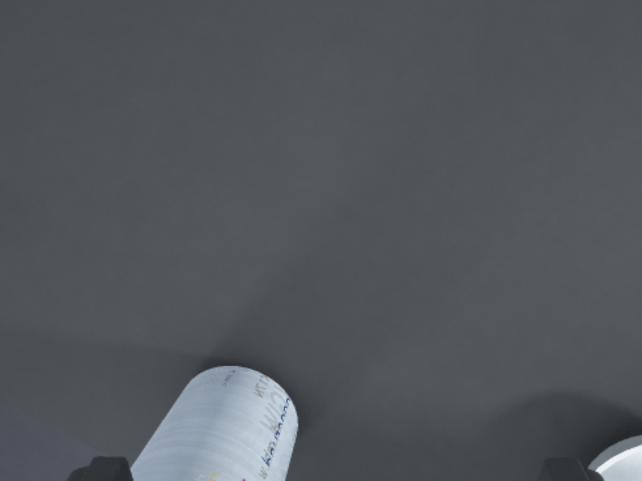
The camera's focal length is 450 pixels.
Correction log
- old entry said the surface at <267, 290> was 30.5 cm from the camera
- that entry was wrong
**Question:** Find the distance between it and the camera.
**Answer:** It's 22.7 cm away.

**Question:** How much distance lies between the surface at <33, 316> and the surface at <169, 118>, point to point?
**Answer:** About 13.8 cm apart.

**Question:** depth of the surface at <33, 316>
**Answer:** The camera is 25 cm from the surface at <33, 316>.

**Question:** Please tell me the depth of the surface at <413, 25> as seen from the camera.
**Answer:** Maybe 18.3 cm.

